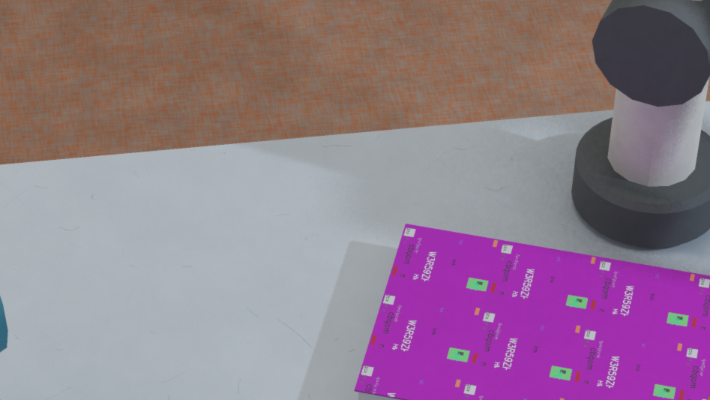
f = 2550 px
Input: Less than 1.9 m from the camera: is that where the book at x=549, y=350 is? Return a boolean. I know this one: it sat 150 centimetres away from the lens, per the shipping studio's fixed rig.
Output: true
